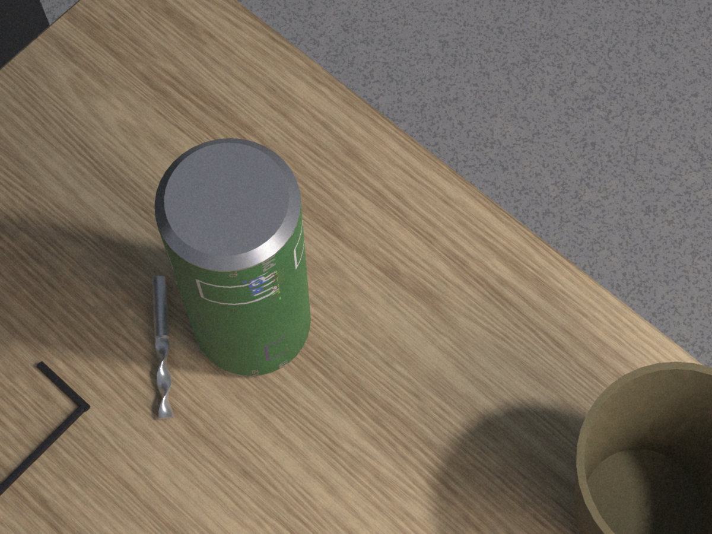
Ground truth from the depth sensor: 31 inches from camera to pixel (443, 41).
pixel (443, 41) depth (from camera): 31 inches
